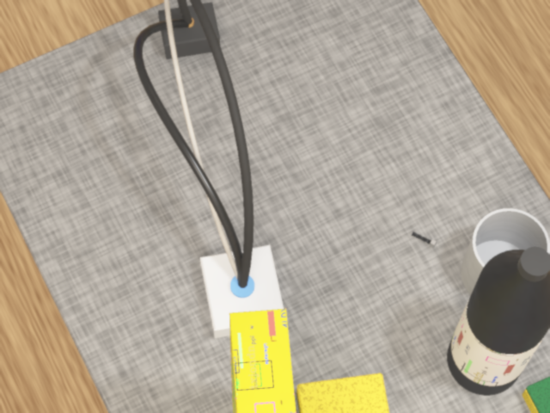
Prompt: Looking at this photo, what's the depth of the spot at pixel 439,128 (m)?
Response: about 1.71m

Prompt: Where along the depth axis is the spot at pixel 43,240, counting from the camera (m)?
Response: about 1.64m

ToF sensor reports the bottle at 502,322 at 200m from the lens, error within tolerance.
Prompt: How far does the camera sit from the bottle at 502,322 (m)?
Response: 200m can't be right. It looks like about 1.36m.

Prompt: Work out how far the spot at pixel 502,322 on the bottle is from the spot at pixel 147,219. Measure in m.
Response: about 0.49m

